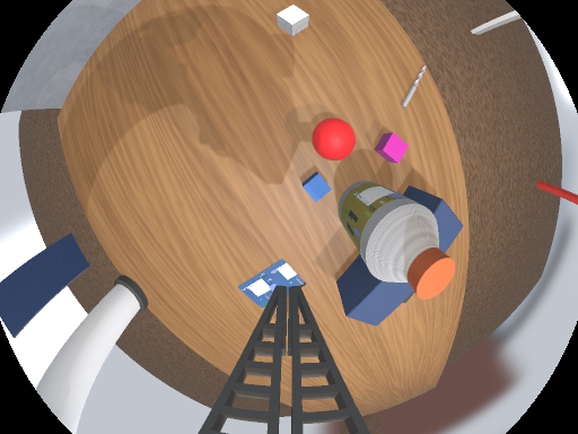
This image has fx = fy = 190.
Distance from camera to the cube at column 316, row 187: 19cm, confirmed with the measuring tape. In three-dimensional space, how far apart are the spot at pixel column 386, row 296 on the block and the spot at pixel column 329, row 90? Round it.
Straight line: 23cm.
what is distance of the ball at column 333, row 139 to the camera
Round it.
Depth: 15cm.
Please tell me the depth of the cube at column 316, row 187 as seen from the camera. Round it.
That's 19cm.
